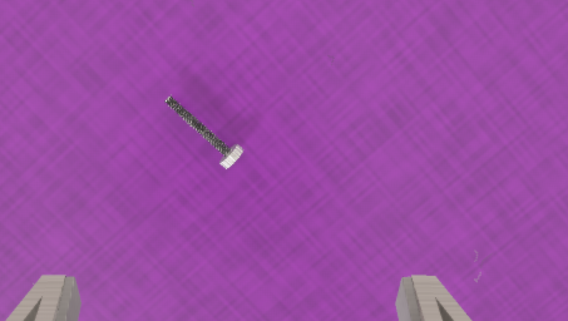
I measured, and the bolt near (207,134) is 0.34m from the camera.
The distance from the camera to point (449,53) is 0.35m.
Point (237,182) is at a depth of 0.36m.
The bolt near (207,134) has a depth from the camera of 0.34m.
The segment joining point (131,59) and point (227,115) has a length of 0.05m.
